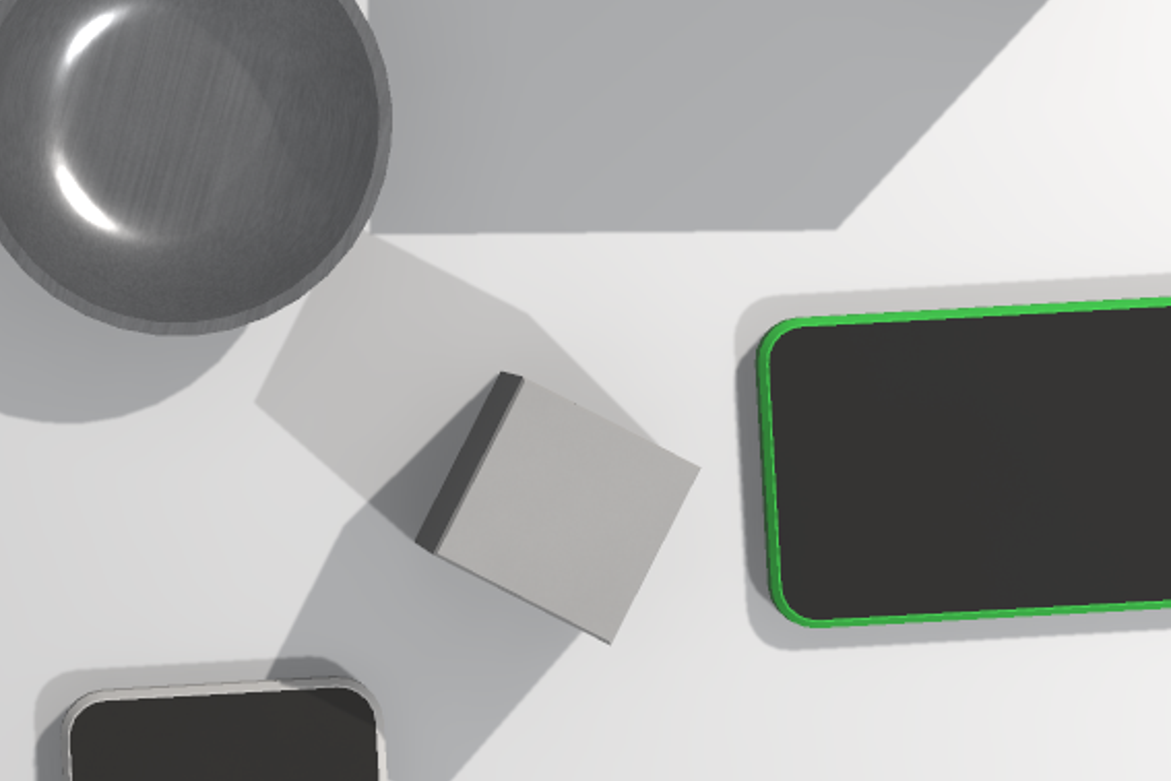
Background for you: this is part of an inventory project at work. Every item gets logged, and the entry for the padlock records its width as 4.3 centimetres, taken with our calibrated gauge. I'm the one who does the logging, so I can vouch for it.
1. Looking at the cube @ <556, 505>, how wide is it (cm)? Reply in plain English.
Roughly 4.8 centimetres.
